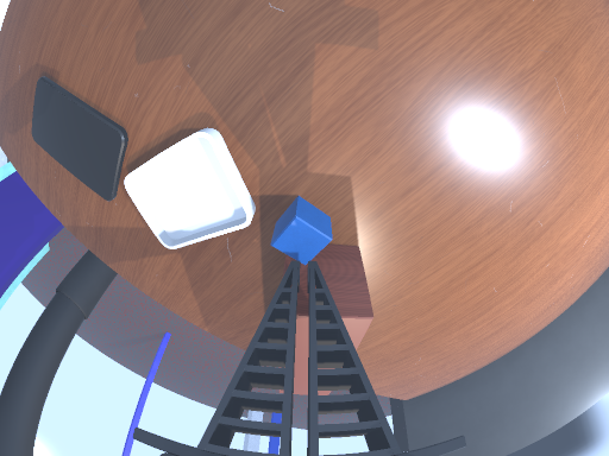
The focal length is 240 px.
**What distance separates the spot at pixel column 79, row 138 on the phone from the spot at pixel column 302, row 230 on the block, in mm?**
215 mm

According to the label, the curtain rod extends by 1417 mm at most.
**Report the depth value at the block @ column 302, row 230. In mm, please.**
152 mm

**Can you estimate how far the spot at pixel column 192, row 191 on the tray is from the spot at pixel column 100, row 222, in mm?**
140 mm

